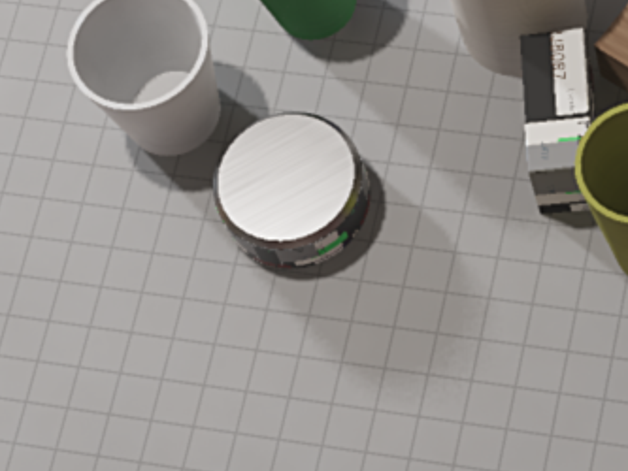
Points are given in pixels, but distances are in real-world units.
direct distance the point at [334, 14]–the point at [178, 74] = 0.1 meters
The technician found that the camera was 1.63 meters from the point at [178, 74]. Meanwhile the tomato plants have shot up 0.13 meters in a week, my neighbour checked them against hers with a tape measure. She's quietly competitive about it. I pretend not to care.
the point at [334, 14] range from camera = 1.6 meters
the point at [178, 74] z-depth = 1.63 meters
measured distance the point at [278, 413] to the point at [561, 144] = 0.22 meters
